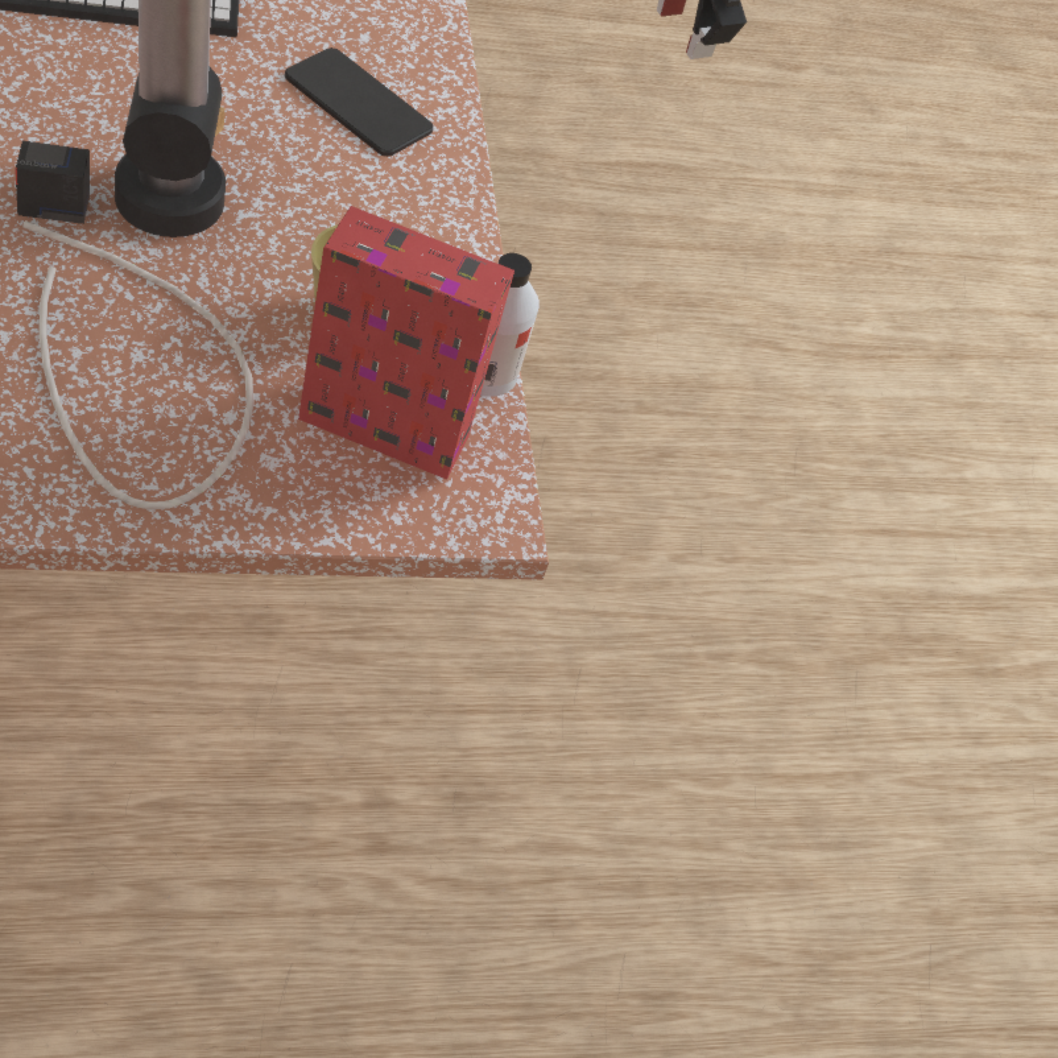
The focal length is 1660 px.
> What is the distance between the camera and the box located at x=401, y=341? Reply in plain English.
Around 4.5 feet.
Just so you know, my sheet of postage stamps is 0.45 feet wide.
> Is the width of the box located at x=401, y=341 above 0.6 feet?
No.
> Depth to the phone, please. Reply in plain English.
Close to 5.8 feet.
